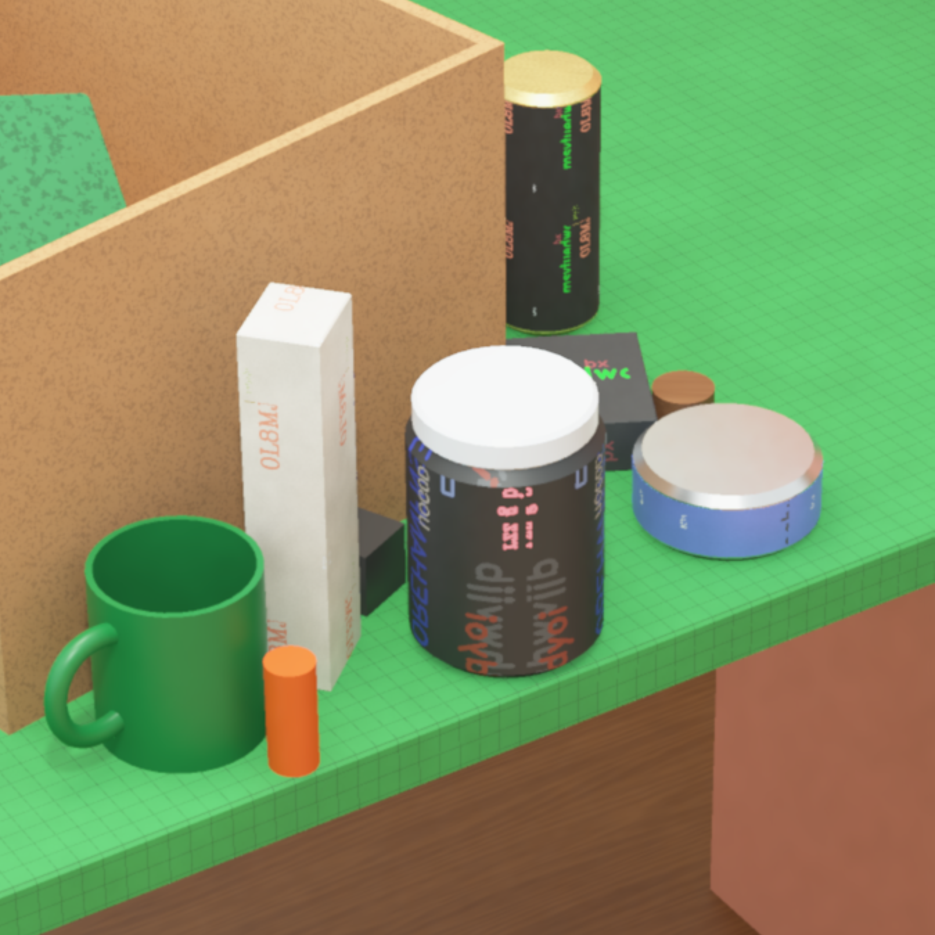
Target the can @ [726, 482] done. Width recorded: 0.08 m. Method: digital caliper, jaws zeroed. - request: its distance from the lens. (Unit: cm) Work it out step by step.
Actual size = 8.0 cm (from the question)
Edge pixels: (632, 482), (822, 482)
Size in the image = 822 - 632 = 190 px
Focal length ≈ 4020 px
Depth = focal length * actual size / size in the image = 4020 * 8.0 / 190 = 169.3 cm
